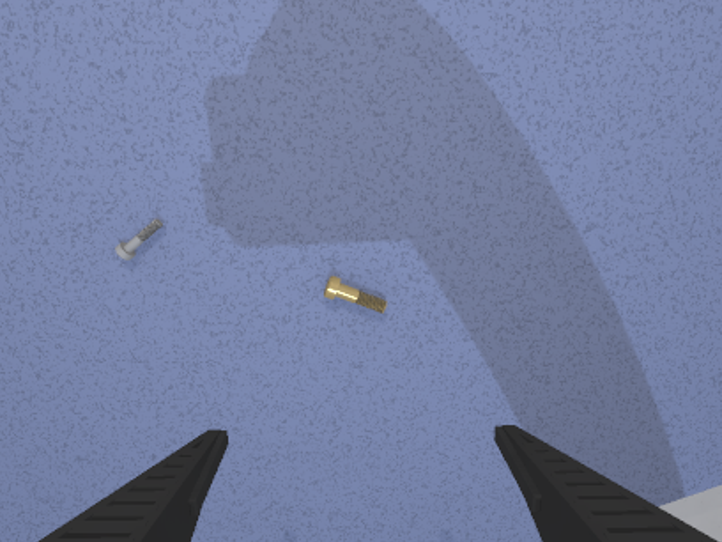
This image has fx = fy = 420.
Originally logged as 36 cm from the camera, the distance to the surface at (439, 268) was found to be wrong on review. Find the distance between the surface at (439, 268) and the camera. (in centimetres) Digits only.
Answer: 23.2
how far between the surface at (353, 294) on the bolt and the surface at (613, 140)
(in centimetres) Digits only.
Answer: 15.5
